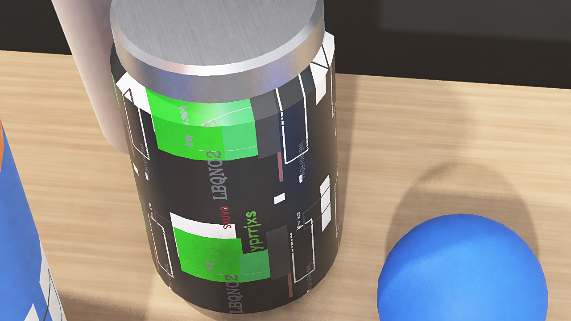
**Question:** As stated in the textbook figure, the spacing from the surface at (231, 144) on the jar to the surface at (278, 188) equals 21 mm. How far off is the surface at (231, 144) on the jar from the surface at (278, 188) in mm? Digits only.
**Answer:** 21

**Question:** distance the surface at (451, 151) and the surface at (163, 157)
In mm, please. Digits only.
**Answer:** 113

